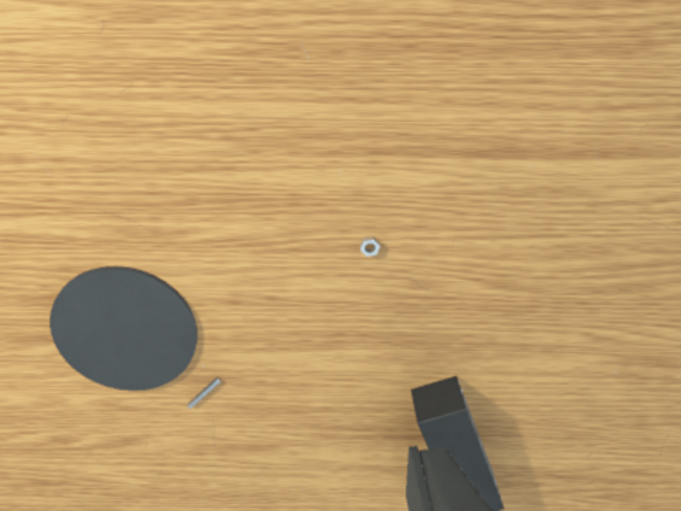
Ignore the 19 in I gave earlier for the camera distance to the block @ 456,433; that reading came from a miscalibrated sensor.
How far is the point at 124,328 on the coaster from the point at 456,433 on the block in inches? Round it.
8 in
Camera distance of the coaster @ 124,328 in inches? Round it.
16 in
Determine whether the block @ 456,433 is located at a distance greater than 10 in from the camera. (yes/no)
Yes
